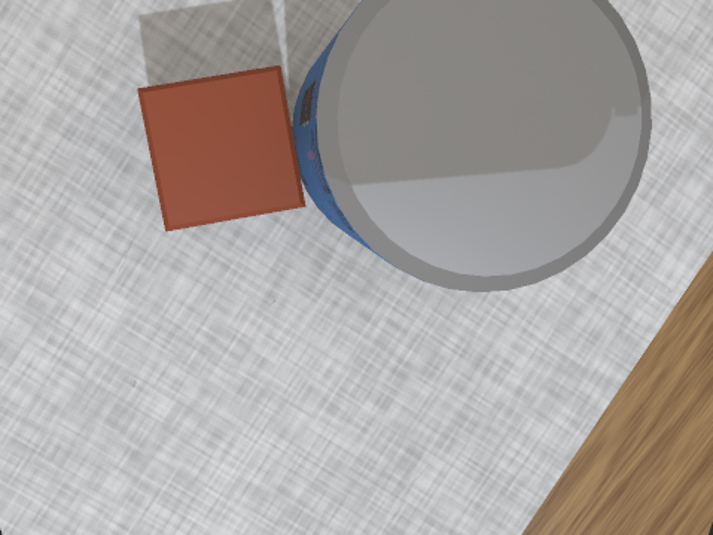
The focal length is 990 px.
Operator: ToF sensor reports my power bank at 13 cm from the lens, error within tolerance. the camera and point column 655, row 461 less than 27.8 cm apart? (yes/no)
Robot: no
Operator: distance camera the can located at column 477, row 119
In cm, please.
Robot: 20.9 cm
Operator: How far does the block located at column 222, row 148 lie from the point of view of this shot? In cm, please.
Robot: 27.3 cm
